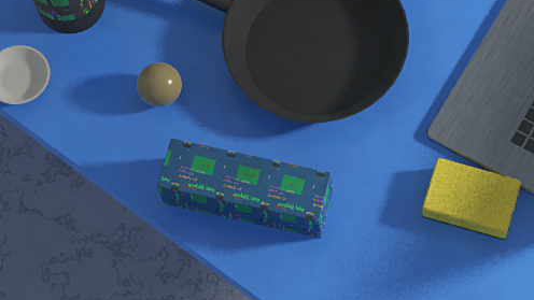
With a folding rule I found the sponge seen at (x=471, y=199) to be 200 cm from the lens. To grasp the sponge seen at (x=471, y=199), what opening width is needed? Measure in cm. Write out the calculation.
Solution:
Distance from the camera = 200.0 cm (given)
Edges: (462, 228), (479, 169)
Apparent size = √((479 - 462)² + (228 - 169)²) = 61 px
Focal length ≈ 1640 px
Physical size = distance from the camera × apparent size / focal length = 200.0 × 61 / 1640 = 7.4 cm
